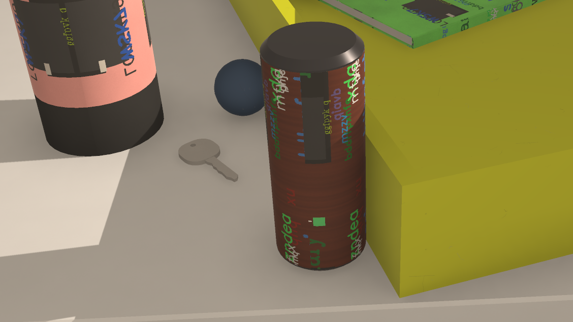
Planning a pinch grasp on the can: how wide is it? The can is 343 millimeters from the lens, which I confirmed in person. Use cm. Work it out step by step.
Depth = 34.3 cm (your figure)
Opposite edges: (267, 146), (365, 145)
Apparent size = √((365 - 267)² + (146 - 145)²) = 98 px
Focal length ≈ 780 px
True size = depth · apparent size / focal length = 34.3 · 98 / 780 = 4.3 cm
